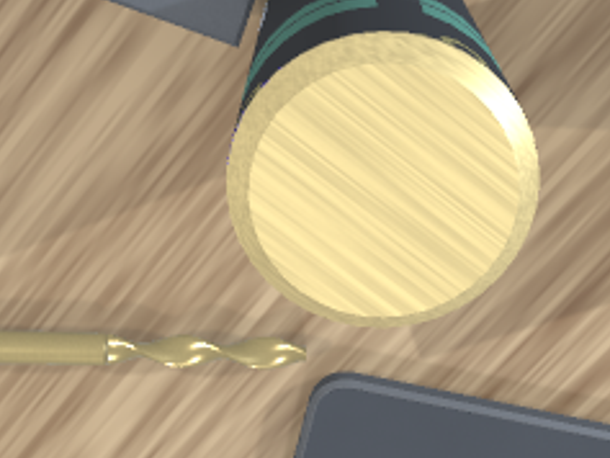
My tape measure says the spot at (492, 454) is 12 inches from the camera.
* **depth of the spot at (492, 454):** 12 inches
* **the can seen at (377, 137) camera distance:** 6.5 inches
